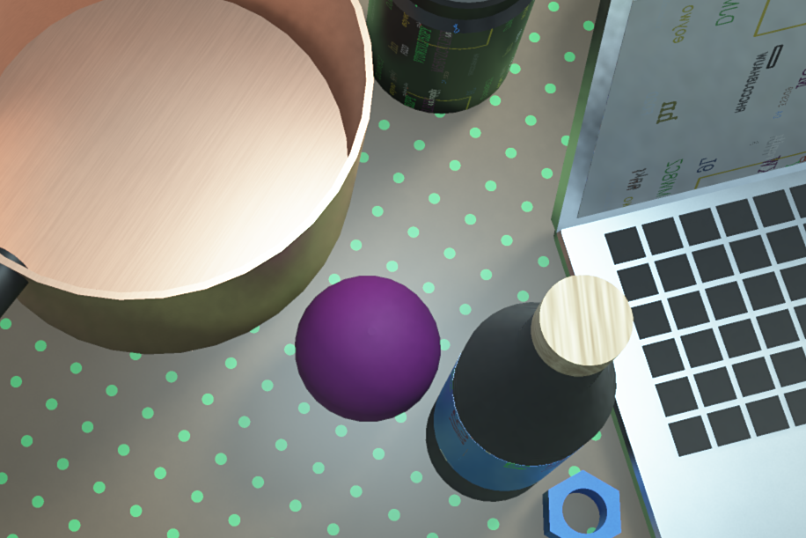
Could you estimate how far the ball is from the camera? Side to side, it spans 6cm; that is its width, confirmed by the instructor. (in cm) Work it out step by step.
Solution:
Actual size = 6.0 cm (your figure)
Endpoints: (295, 348), (440, 348)
Size in the image = 440 - 295 = 145 px
Focal length ≈ 1460 px
Depth = focal length * actual size / size in the image = 1460 * 6.0 / 145 = 60.4 cm
